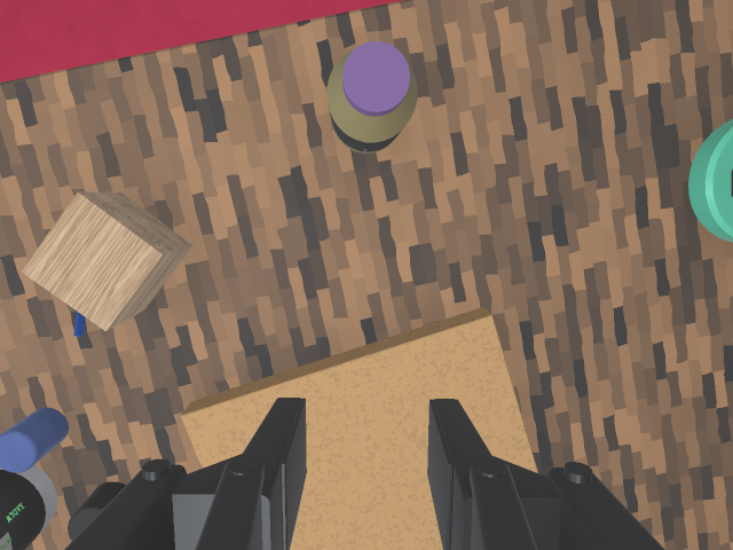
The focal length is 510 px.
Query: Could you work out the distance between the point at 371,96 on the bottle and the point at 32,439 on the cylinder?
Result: 304 millimeters.
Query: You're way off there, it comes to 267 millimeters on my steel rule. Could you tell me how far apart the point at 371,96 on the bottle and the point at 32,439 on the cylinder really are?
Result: 267 millimeters.
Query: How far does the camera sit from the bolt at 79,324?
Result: 308 millimeters.
